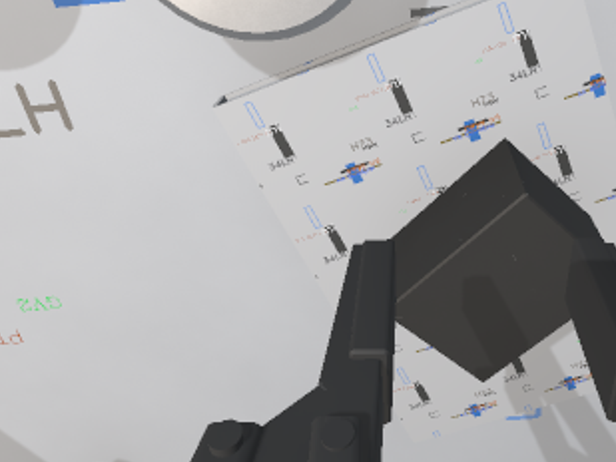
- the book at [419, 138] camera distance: 217 mm
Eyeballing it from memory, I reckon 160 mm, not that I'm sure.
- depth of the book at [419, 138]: 217 mm
